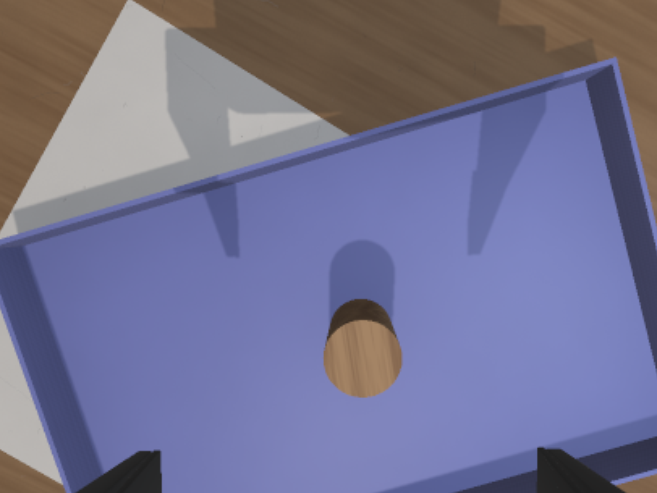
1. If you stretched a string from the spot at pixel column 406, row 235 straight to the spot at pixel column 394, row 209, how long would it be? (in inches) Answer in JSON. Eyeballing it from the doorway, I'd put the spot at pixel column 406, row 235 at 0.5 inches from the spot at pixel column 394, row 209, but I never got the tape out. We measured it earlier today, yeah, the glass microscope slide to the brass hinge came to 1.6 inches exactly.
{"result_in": 0.6}
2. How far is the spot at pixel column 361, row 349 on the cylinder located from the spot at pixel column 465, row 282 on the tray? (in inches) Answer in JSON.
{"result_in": 3}
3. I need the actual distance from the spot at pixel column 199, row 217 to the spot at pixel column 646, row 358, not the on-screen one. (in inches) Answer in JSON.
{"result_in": 9.2}
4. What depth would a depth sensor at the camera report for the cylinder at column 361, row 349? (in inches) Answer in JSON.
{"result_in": 7.4}
